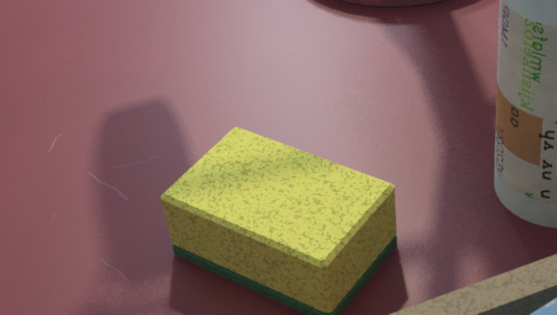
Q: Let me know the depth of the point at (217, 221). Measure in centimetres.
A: 46.9 centimetres.
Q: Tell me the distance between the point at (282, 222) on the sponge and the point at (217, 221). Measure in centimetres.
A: 2.9 centimetres.
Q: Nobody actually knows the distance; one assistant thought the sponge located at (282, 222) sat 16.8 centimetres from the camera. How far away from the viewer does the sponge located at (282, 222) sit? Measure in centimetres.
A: 46.2 centimetres.
